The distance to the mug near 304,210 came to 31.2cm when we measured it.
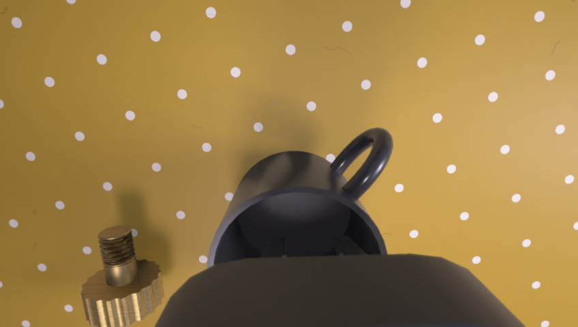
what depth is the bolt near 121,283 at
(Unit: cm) The camera is 28.4cm from the bolt near 121,283.
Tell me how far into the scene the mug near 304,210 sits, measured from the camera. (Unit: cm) 31.2cm, as you mentioned.
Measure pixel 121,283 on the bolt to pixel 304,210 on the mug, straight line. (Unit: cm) 17.9cm
